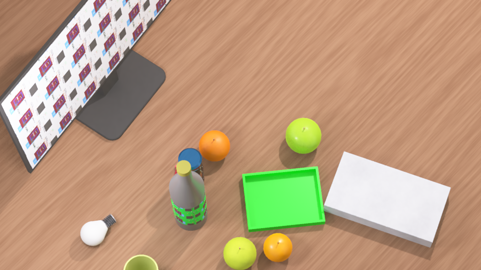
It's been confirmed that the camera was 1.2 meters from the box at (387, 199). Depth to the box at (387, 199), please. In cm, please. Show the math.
Distance ≈ 120.0 cm (your figure)
So the depth is 120.0 cm.
